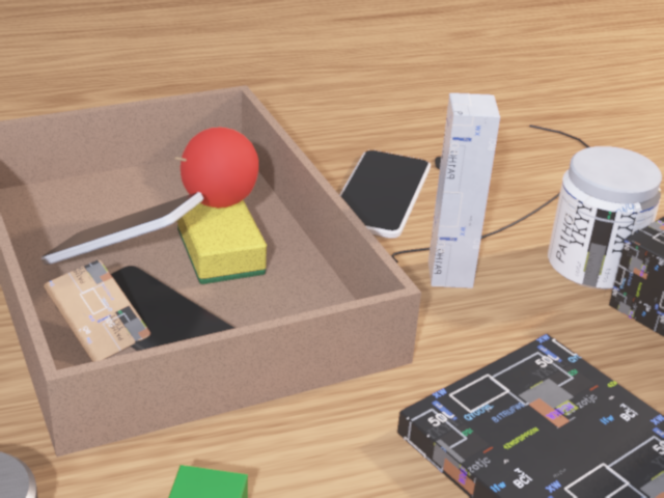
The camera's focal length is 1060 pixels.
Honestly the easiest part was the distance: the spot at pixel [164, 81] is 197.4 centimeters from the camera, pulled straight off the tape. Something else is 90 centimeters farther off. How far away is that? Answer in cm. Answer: That comes to 287.4 centimeters.
